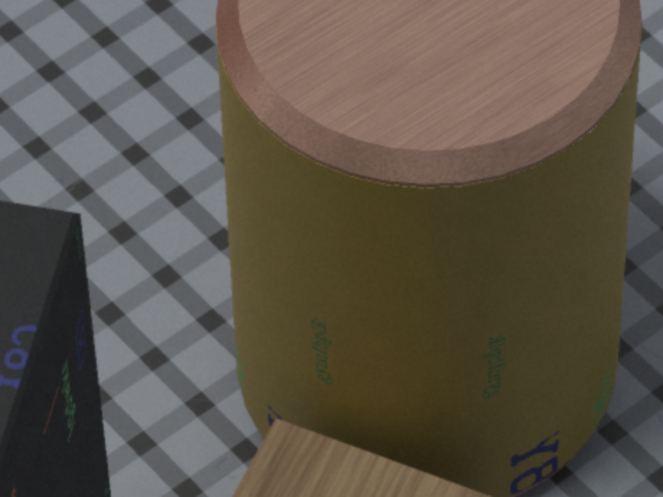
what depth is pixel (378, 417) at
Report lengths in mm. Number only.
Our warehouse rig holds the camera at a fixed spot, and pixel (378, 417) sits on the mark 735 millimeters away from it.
735
